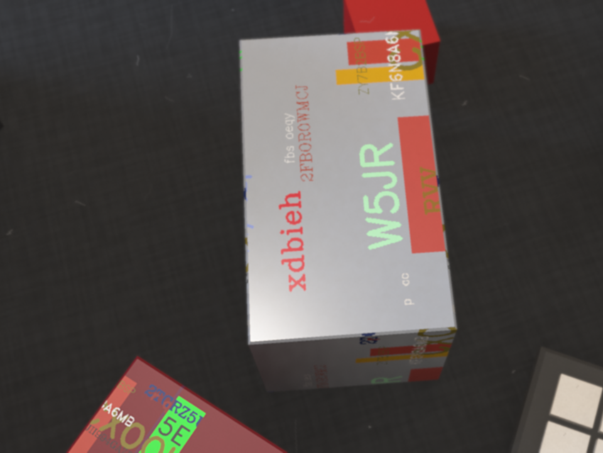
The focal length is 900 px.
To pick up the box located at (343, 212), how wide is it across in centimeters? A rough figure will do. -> 7
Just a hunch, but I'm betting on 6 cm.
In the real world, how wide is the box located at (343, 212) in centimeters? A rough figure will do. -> 7
